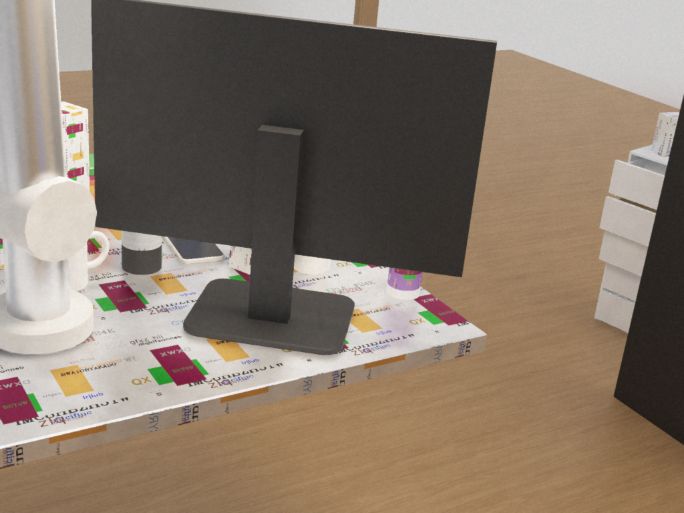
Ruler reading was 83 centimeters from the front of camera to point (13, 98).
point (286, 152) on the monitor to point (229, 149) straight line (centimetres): 6
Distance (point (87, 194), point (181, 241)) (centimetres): 28
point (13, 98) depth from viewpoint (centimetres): 83
